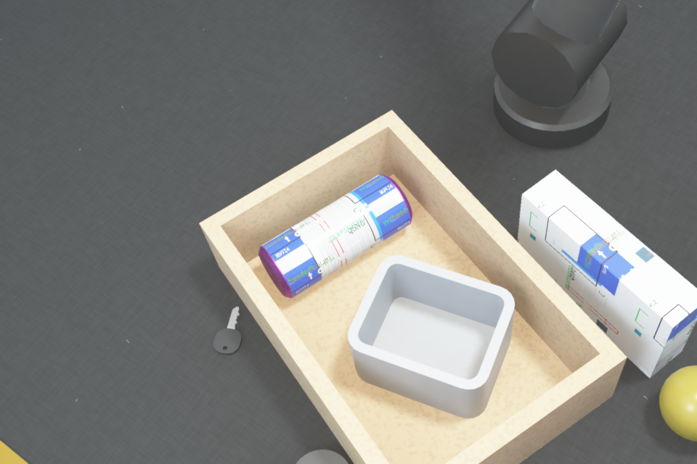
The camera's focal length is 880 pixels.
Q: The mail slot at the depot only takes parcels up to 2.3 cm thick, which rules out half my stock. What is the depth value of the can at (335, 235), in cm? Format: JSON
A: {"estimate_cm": 75.2}
